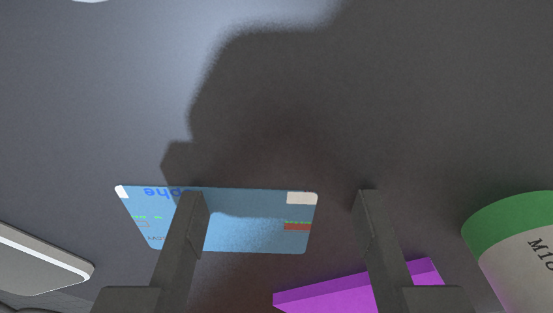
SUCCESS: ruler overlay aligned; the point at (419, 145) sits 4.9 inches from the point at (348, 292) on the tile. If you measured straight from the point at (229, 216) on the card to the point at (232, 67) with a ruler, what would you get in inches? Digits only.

3.1

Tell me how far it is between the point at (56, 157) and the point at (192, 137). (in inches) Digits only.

2.3

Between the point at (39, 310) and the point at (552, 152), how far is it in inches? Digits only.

15.3

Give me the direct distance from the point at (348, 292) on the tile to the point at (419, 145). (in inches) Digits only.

4.9

